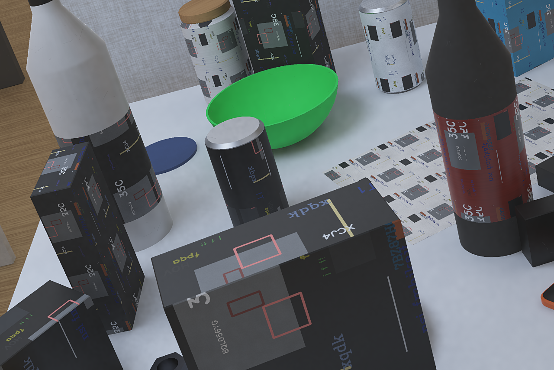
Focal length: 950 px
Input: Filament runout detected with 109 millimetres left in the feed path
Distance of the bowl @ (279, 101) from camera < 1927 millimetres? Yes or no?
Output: Yes.
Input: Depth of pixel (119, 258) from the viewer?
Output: It's 964 millimetres away.
